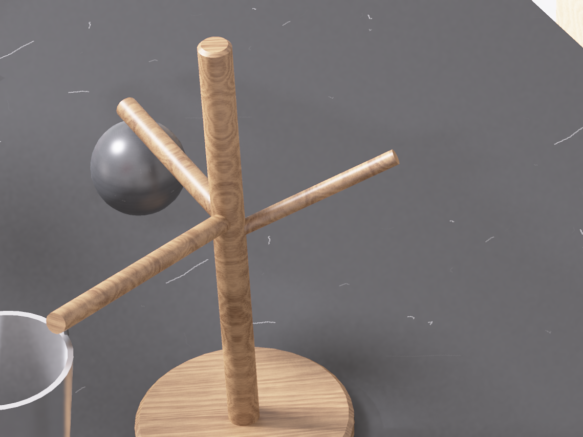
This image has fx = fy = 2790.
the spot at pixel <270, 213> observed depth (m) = 1.55
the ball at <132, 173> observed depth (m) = 1.6
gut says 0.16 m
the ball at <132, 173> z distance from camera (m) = 1.6
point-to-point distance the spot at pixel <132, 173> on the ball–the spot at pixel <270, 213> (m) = 0.1
